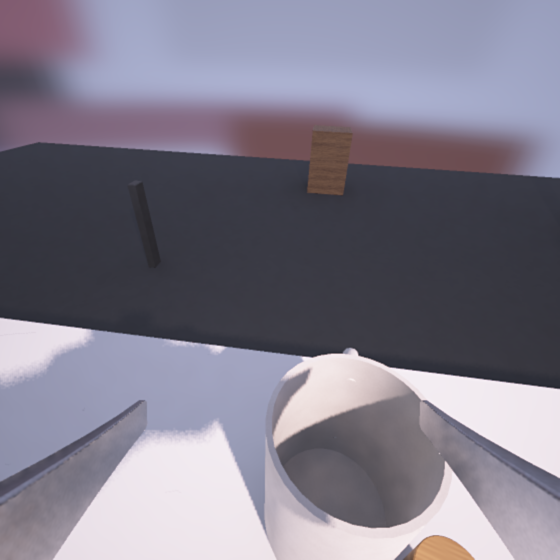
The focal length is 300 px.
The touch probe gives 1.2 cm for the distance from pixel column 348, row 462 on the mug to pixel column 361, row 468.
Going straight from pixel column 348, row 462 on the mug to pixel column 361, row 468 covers 1.2 cm.
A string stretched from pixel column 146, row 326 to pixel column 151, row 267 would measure 65.3 cm.
